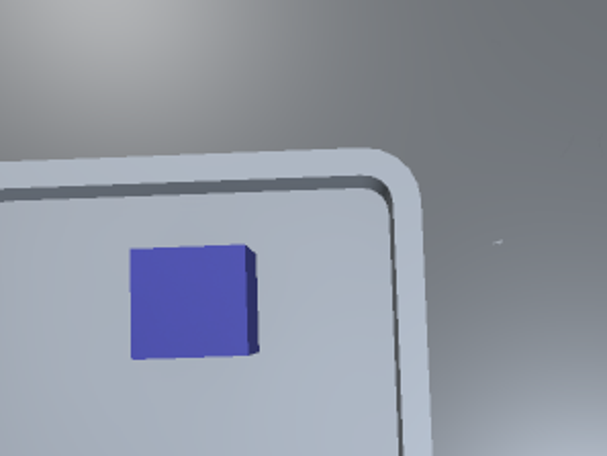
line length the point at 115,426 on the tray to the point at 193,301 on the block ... 6 cm
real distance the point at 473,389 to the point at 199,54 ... 14 cm
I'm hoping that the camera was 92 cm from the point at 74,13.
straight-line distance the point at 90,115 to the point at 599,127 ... 16 cm
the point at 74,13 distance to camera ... 27 cm
